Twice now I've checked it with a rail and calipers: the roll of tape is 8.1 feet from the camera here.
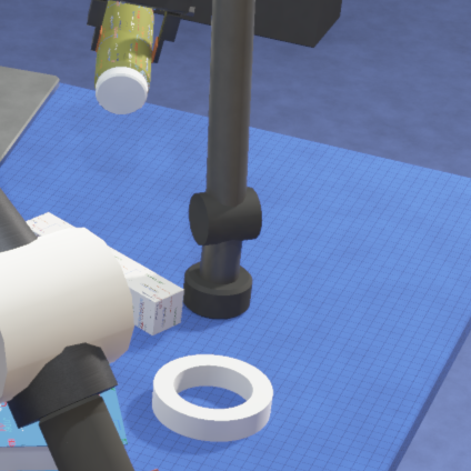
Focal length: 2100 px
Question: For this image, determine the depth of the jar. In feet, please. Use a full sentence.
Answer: The depth of the jar is 9.4 feet.

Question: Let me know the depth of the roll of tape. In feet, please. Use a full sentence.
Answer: The distance from the camera to the roll of tape is 8.1 feet.

